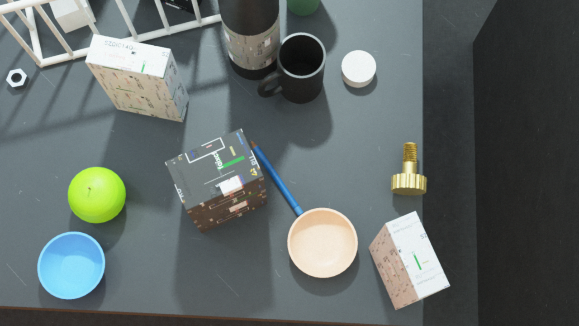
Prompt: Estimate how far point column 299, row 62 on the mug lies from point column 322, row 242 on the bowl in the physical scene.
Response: 267 millimetres

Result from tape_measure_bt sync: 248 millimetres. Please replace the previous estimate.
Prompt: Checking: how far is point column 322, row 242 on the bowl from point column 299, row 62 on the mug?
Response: 248 millimetres

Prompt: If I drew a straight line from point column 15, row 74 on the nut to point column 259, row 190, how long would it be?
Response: 388 millimetres

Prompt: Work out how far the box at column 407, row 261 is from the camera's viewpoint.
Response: 744 millimetres

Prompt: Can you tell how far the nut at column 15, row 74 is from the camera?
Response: 974 millimetres

